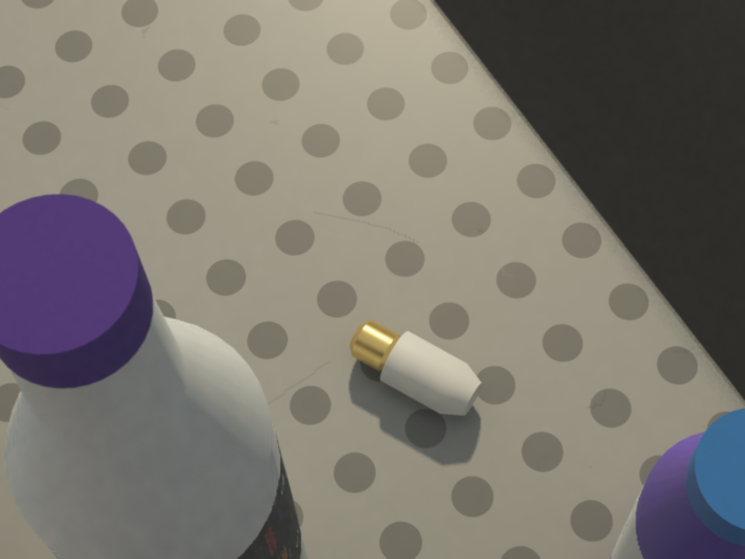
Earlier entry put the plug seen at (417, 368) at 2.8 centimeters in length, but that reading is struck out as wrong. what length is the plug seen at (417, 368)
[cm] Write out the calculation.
Distance: about 49.2 cm
Opposite edges: (355, 334), (474, 400)
Apparent size = sqrt((474 - 355)^2 + (400 - 334)^2) = 136 px
Focal length: about 1570 px
True size = distance * apparent size / focal length = 49.2 * 136 / 1570 = 4.3 cm
